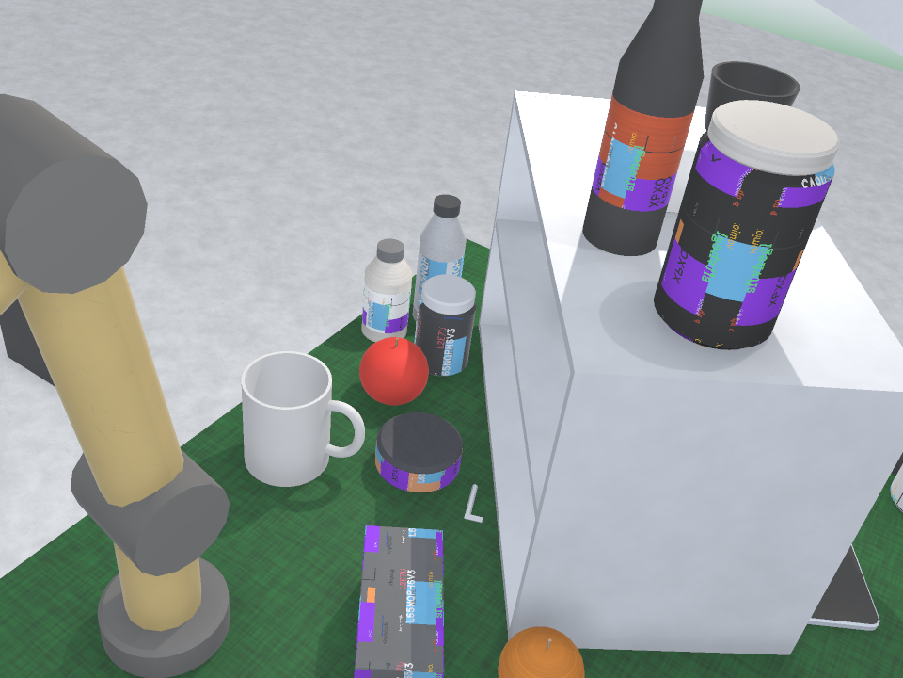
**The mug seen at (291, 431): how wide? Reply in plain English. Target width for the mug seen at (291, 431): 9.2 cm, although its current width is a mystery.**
Approximately 10.7 cm.

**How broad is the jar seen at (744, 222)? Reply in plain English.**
Close to 8.2 cm.

